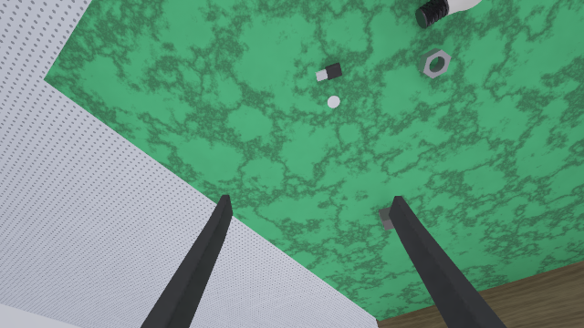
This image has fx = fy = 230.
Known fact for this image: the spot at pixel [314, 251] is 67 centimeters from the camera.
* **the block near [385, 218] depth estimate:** 54 centimeters
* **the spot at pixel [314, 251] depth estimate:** 67 centimeters
